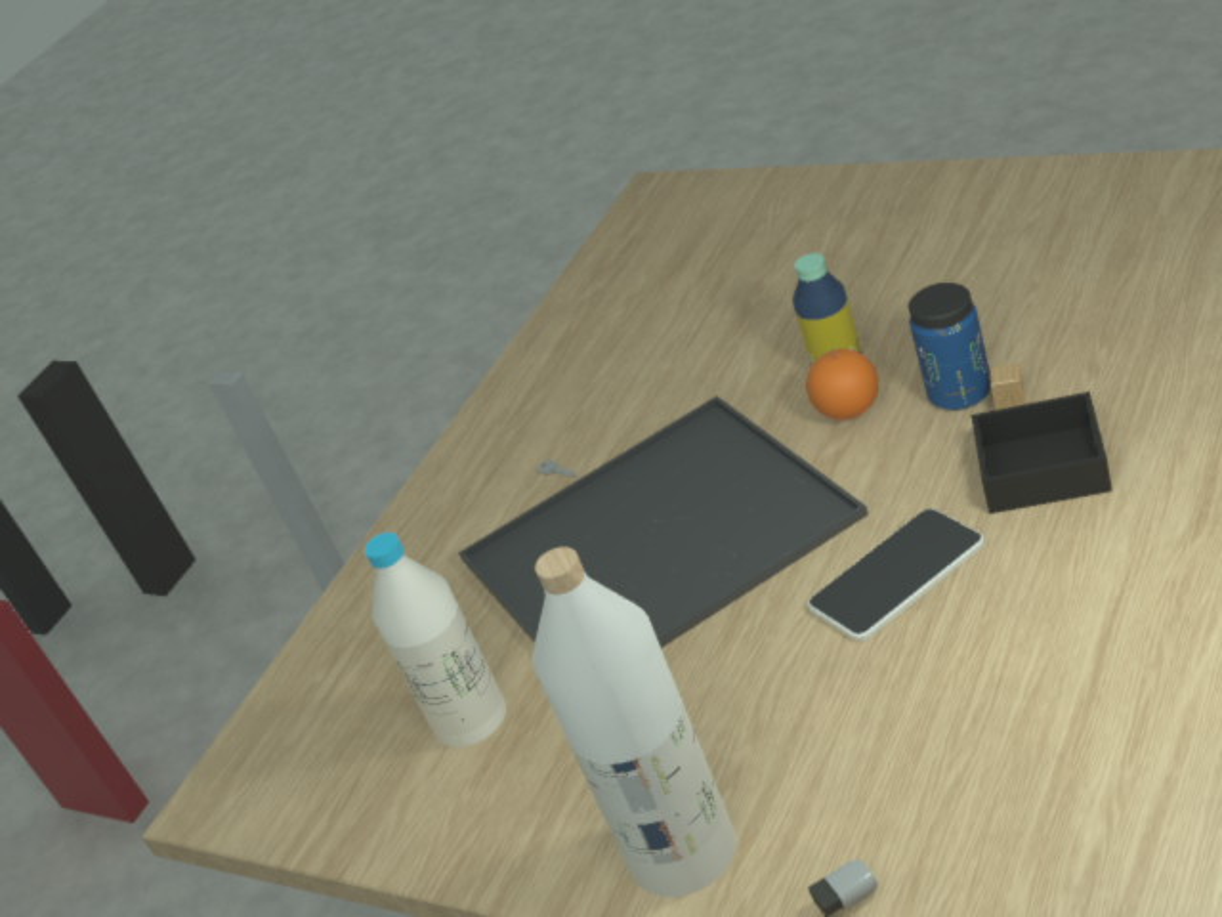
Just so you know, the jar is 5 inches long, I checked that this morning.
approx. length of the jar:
5 inches.
